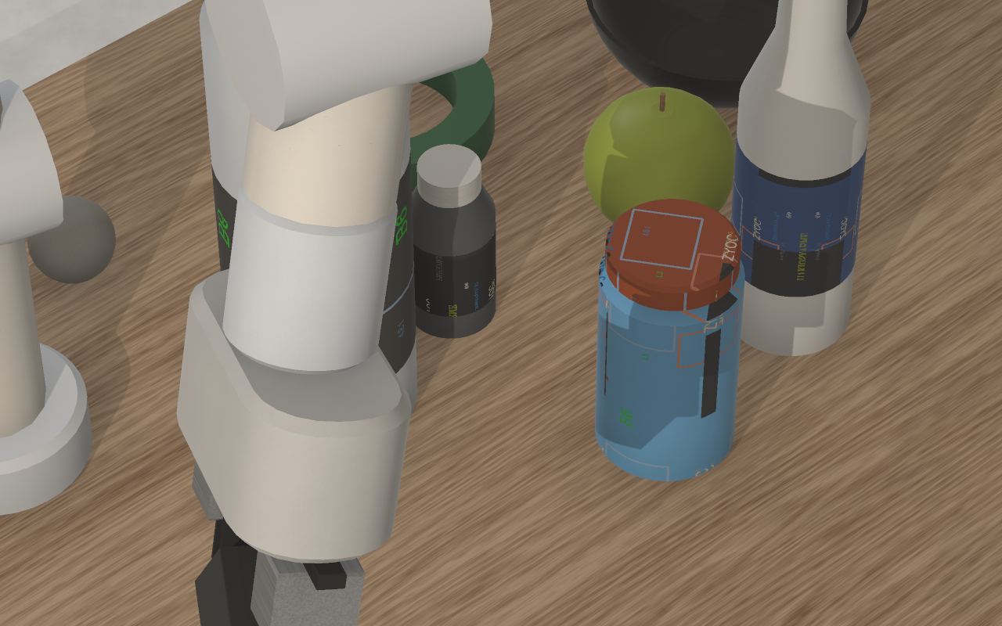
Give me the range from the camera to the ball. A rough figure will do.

The depth of the ball is 162cm.

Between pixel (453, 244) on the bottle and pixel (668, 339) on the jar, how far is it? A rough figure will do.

As the crow flies, pixel (668, 339) on the jar to pixel (453, 244) on the bottle is 14cm.

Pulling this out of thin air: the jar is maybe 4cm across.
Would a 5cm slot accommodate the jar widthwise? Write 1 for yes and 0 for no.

0

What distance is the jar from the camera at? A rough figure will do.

The jar sits 149cm from the camera.

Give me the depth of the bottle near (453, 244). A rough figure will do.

The bottle near (453, 244) sits 158cm from the camera.

